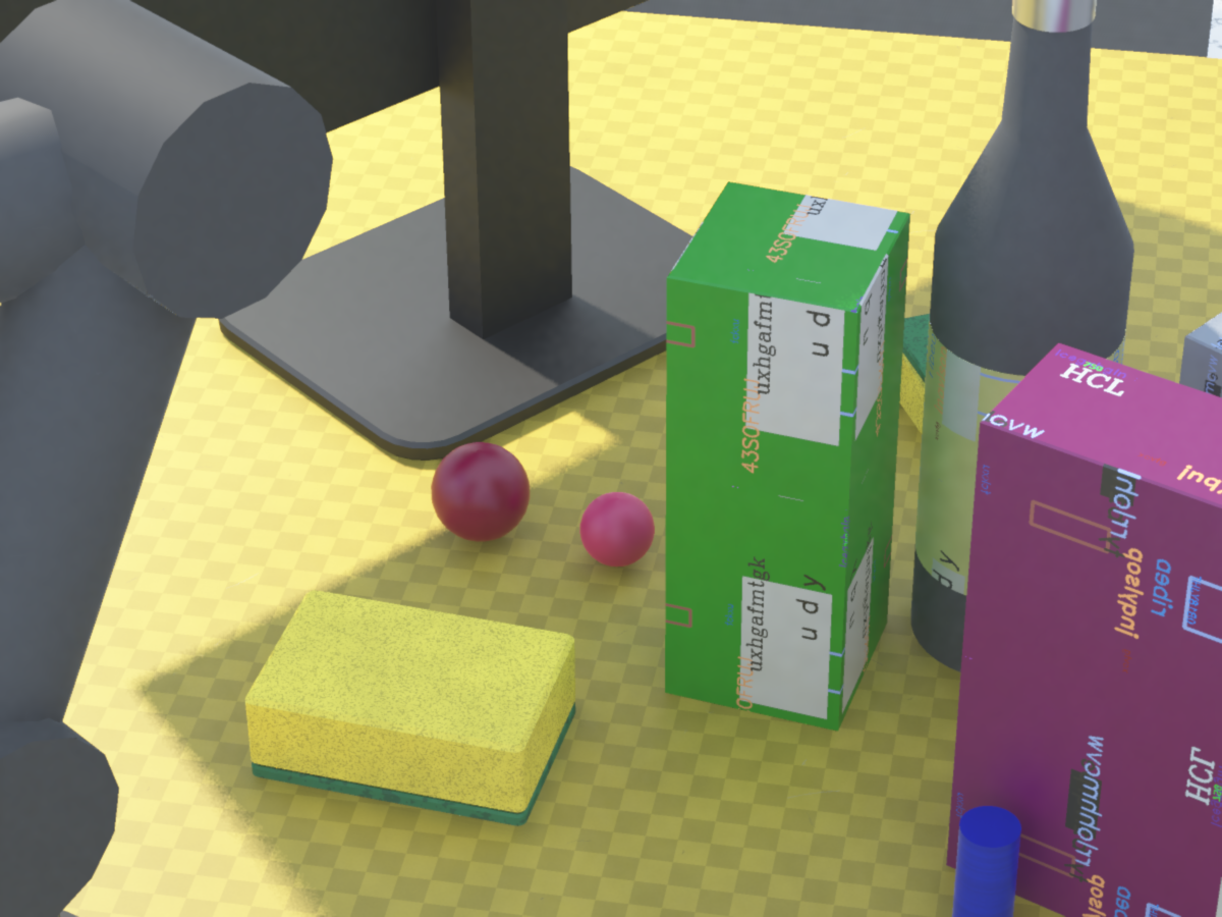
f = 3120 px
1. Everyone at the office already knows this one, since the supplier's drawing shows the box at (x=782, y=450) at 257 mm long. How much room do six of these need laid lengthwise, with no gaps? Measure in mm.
1542
